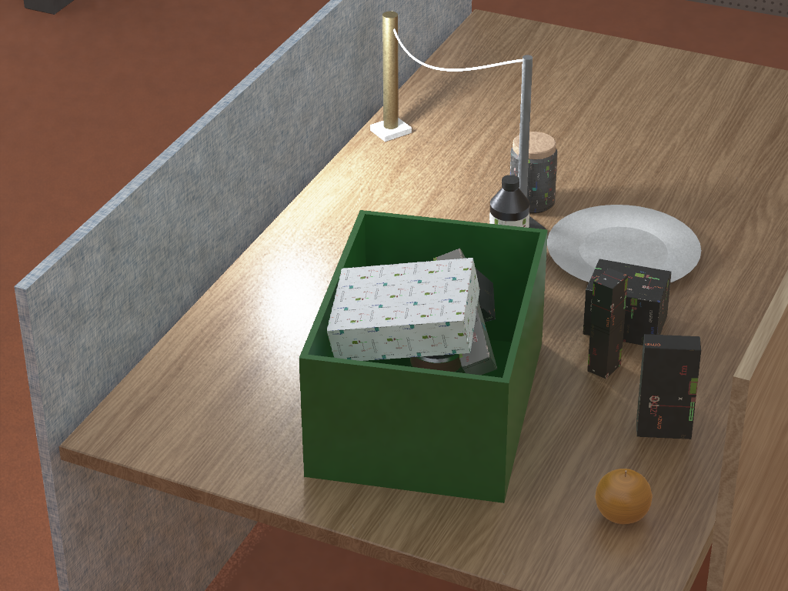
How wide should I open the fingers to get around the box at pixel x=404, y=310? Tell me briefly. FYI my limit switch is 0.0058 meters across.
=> Looks like 0.22 meters.
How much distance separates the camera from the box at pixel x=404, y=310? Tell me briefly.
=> The camera is 2.69 meters from the box at pixel x=404, y=310.
